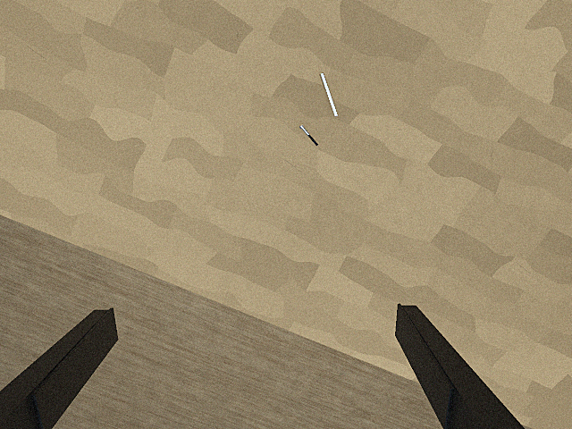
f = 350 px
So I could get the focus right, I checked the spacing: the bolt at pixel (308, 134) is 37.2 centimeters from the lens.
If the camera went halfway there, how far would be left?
It works out to 18.6 centimeters.
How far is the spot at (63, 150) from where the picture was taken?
The camera is 39.1 centimeters from the spot at (63, 150).
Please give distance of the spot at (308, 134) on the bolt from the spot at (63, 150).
It comes to 27.4 centimeters.
